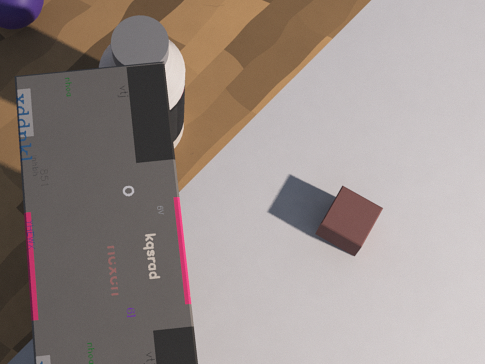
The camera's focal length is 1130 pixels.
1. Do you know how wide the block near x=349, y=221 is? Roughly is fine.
0.03 meters.
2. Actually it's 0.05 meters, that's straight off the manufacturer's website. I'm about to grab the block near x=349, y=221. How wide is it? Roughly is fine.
0.05 meters.
